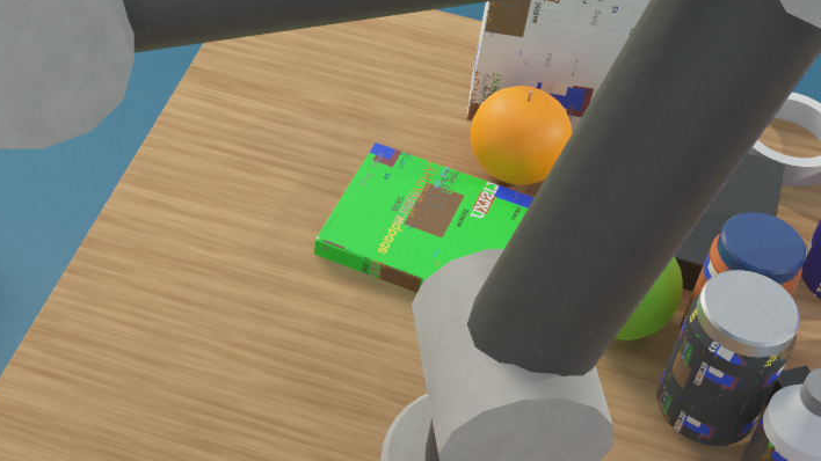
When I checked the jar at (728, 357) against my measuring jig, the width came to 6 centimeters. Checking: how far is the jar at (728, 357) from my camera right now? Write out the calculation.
Actual span ≈ 6.0 cm (given)
Opposite edges: (680, 334), (775, 381)
Span in the image = sqrt((775 - 680)^2 + (381 - 334)^2) = 106 px
Focal length ≈ 1350 px
Distance from the camera = focal length * actual span / span in the image = 1350 * 6.0 / 106 = 76.4 cm
